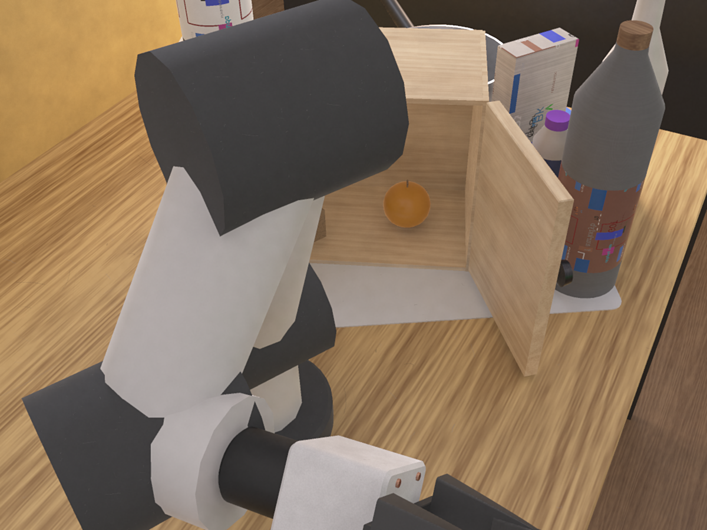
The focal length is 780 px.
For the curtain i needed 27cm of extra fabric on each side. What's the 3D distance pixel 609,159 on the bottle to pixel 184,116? About 50.6cm.
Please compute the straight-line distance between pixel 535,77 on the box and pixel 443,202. About 19.9cm.
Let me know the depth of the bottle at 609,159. About 77.1cm.
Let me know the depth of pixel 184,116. About 39.8cm.
